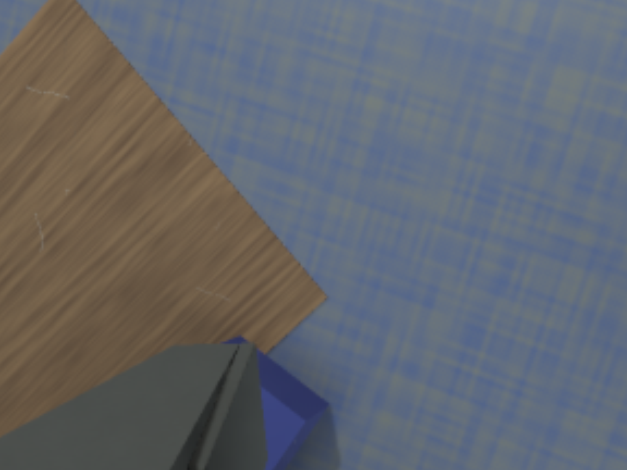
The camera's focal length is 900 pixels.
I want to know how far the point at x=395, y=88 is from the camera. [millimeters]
roughly 415 mm
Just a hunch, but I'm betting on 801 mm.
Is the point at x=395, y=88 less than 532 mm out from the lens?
yes
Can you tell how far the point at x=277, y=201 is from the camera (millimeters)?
roughly 439 mm
